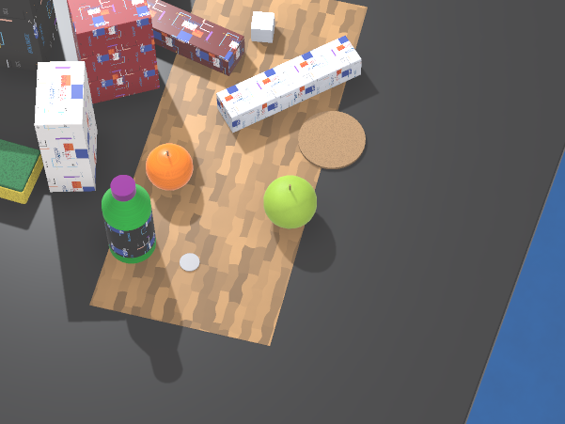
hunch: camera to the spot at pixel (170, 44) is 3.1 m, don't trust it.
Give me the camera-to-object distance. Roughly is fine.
2.4 m

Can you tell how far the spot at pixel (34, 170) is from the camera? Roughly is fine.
2.3 m

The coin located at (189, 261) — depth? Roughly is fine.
2.3 m

